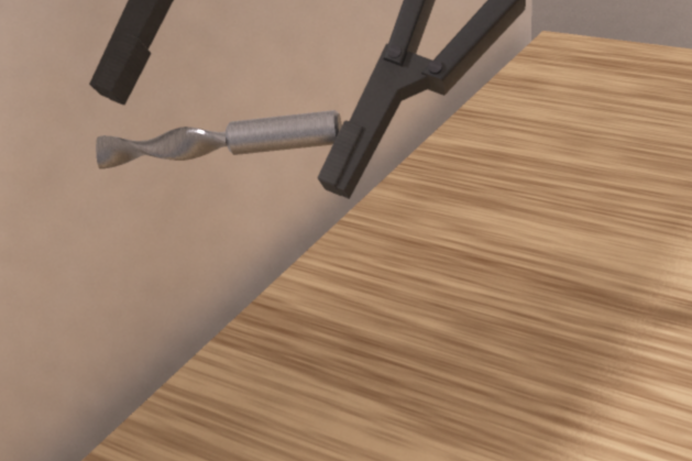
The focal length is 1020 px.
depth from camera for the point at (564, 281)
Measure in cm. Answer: 53.9 cm.
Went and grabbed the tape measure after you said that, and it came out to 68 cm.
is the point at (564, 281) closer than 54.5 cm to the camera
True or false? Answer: false
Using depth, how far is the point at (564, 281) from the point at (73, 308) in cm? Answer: I get 32 cm.
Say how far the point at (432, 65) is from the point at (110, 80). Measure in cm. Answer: Straight line: 14.5 cm.
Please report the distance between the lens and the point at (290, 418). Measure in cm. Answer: The depth is 58.5 cm.
